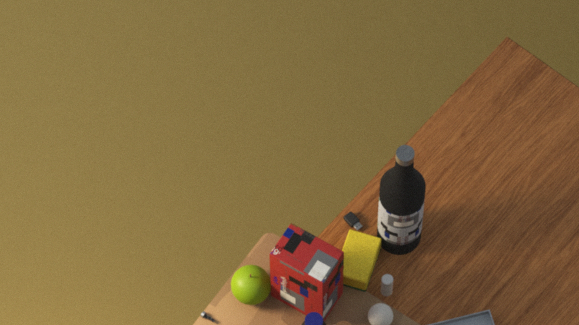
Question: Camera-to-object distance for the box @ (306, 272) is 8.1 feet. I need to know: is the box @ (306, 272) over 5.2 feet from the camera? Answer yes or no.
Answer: Yes.

